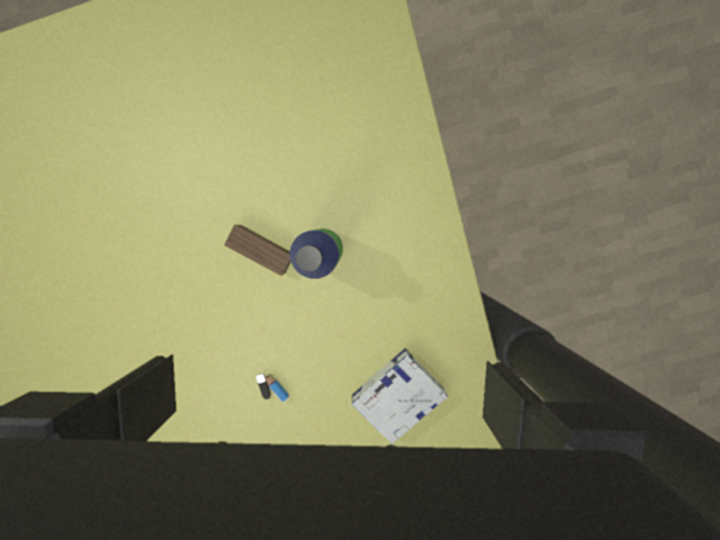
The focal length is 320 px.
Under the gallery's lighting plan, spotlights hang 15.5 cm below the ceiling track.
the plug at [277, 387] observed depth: 54 cm
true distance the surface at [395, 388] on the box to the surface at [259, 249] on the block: 30.8 cm
